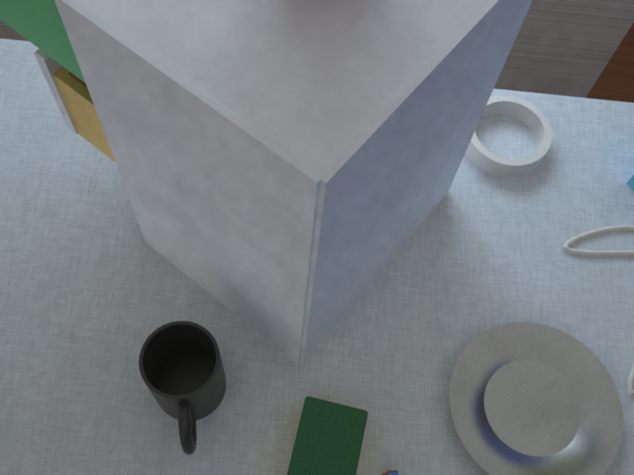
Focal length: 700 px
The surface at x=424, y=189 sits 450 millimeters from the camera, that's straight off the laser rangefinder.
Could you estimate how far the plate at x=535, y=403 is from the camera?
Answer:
Around 472 millimeters
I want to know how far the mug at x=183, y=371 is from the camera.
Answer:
Around 469 millimeters
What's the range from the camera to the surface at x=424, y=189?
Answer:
450 millimeters
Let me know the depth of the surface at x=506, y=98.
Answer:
Around 568 millimeters
